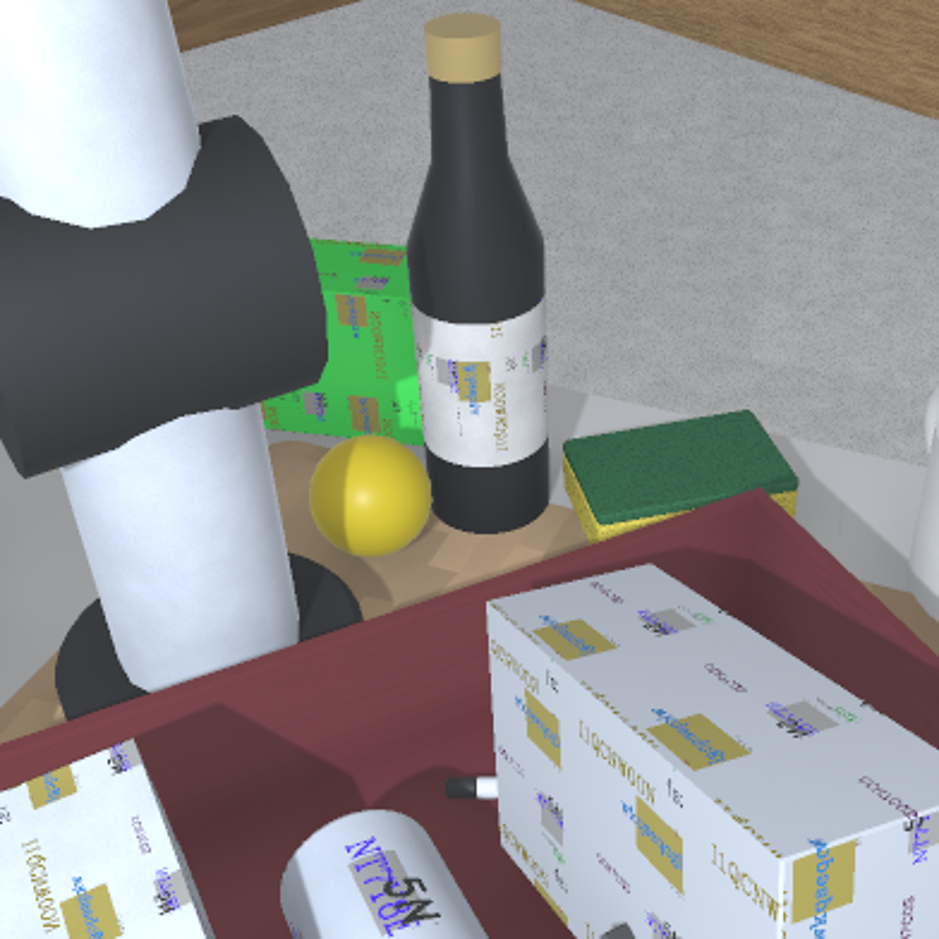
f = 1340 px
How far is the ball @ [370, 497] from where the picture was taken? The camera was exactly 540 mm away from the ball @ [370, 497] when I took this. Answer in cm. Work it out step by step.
Distance from the camera = 54.0 cm (from the question)
No estimate is needed, so the answer is 54.0 cm.
